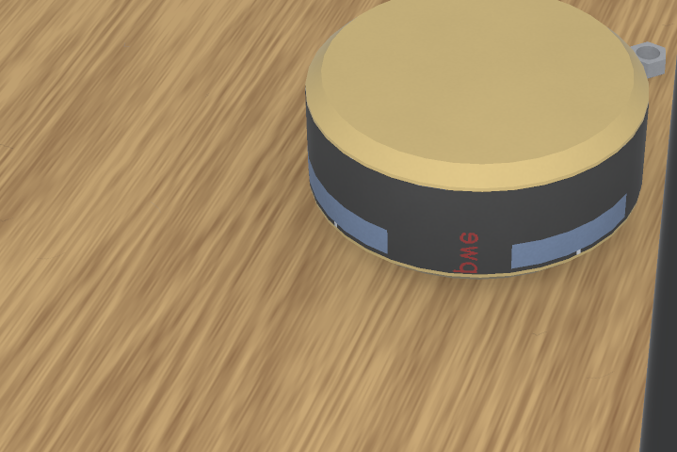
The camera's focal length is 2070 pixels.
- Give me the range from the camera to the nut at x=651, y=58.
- Relative to the camera, the nut at x=651, y=58 sits at a depth of 571mm.
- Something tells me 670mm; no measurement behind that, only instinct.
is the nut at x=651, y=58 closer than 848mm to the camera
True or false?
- true
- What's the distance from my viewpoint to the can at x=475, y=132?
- In camera coordinates, the can at x=475, y=132 has a depth of 488mm.
